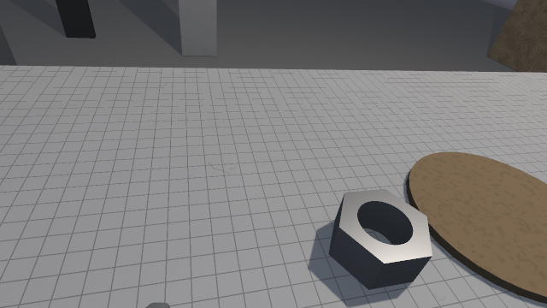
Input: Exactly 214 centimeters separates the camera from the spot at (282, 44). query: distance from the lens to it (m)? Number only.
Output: 2.14
